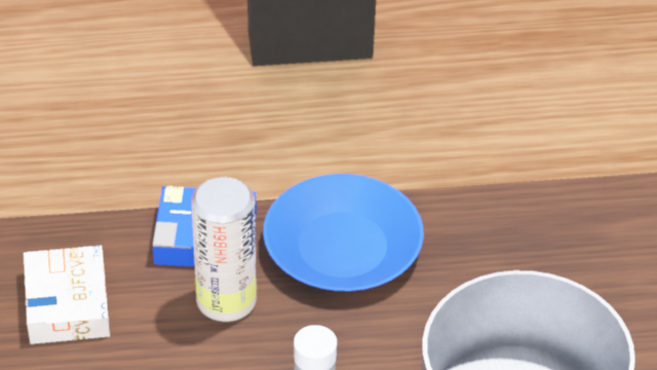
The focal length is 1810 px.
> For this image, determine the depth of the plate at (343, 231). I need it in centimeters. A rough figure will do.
167
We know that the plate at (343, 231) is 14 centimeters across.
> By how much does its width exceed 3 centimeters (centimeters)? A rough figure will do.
11
